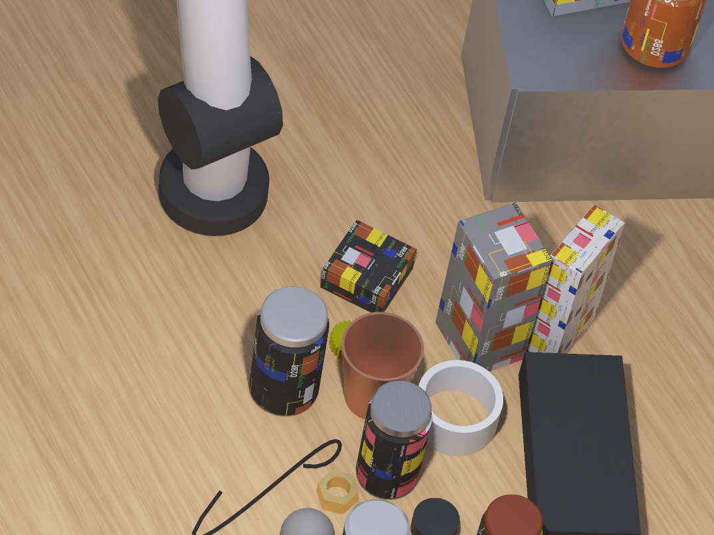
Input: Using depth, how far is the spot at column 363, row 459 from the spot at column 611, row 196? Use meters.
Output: 0.5 m
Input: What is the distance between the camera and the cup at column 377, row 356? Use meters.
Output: 2.62 m
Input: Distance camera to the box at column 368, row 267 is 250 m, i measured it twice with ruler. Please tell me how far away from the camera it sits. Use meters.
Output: It looks closer to 2.68 m, so I'd double-check that 250 m.
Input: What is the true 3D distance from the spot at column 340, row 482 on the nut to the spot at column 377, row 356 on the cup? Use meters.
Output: 0.15 m
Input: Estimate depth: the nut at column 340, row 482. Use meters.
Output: 2.55 m
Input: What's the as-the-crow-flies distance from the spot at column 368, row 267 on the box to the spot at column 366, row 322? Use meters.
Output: 0.12 m
